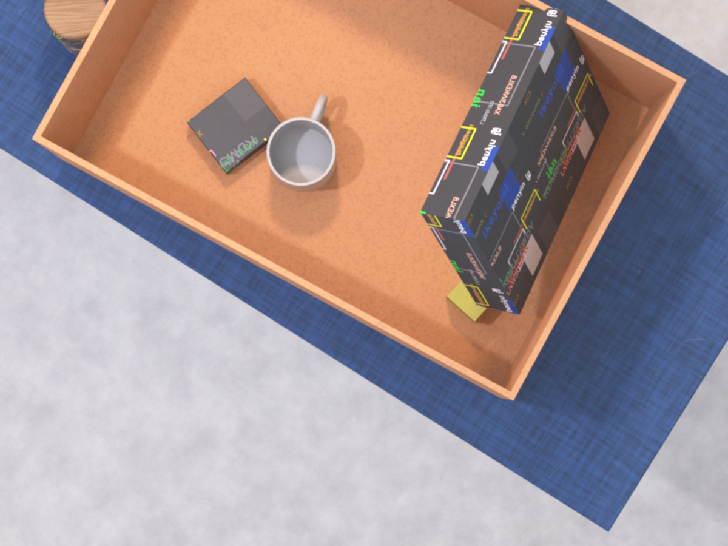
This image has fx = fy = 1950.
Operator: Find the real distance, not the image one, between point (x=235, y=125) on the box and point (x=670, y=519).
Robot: 1.22 m.
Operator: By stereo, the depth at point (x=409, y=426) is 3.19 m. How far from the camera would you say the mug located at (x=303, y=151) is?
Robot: 2.35 m.
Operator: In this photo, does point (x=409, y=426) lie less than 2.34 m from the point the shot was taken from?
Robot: Nope.
